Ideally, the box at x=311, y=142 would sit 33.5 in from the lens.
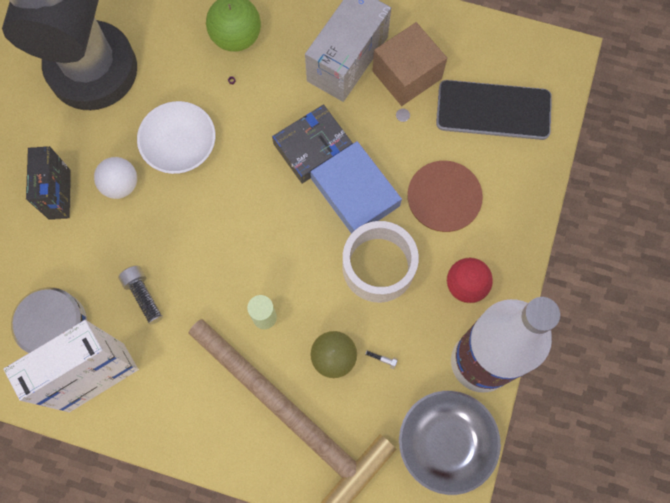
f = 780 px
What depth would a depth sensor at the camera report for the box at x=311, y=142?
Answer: 40.4 in
